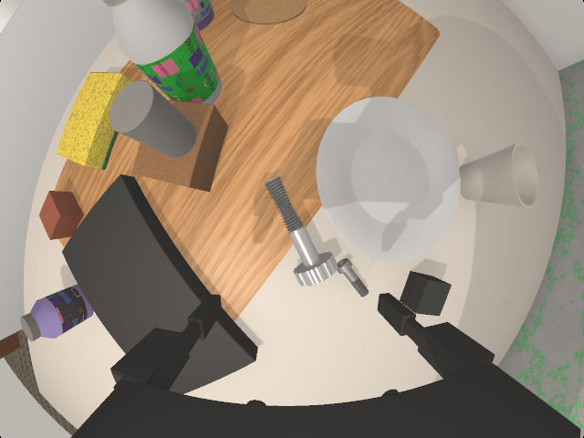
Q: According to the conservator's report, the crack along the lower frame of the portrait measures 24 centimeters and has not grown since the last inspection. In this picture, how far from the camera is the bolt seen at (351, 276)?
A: 20.7 centimeters
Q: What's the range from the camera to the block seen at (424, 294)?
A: 18.8 centimeters
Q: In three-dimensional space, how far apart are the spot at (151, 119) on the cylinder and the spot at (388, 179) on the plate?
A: 20.8 centimeters
